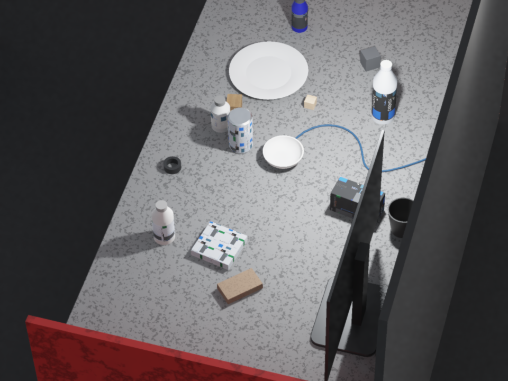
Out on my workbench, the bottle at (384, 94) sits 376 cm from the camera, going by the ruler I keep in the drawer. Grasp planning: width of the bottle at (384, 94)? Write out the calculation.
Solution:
Depth ≈ 376.0 cm (given)
Endpoints: (372, 91), (395, 93)
Apparent span = √((395 − 372)² + (93 − 91)²) = 23 px
Focal length ≈ 1700 px
True span = depth × apparent span / focal length = 376.0 × 23 / 1700 = 5.1 cm
